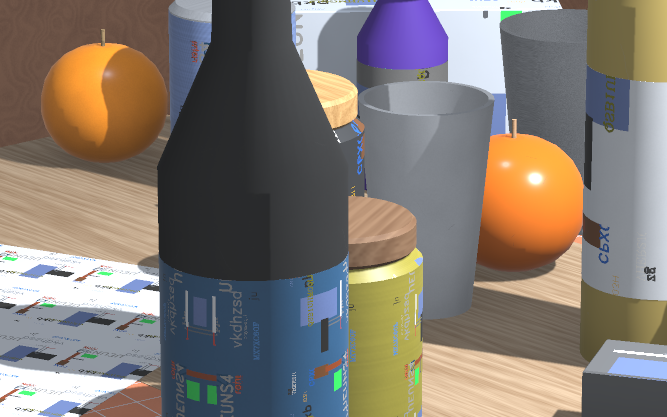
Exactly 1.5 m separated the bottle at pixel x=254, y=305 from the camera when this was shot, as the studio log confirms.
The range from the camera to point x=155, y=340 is 1.95 m.
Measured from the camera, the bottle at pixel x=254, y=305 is 1.5 m away.
